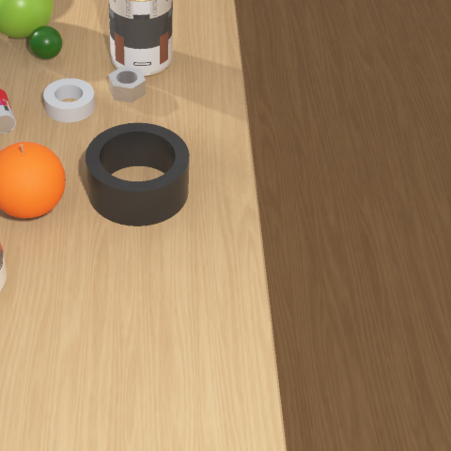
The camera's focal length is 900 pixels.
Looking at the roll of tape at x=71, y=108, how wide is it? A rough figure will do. 6 cm
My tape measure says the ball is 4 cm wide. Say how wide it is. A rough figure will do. 4 cm
